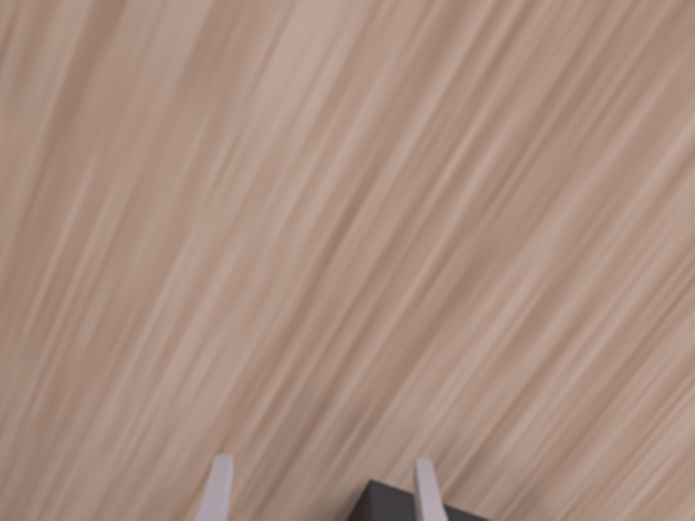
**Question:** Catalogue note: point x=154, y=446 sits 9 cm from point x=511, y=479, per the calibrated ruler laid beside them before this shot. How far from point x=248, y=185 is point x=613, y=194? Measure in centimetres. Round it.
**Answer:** 8 cm

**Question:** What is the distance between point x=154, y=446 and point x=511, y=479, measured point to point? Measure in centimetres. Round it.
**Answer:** Using the given value, 9 cm.

